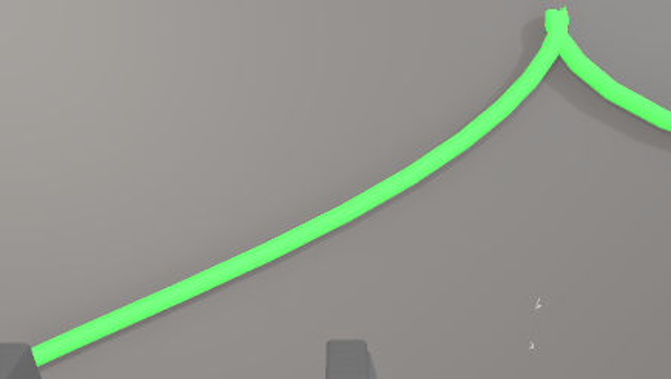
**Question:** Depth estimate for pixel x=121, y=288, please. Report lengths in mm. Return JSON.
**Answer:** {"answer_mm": 158}

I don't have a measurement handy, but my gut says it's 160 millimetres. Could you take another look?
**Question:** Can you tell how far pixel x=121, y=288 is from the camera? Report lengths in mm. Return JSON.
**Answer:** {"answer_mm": 158}

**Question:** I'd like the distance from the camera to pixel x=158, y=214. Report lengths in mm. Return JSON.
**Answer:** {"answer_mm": 161}

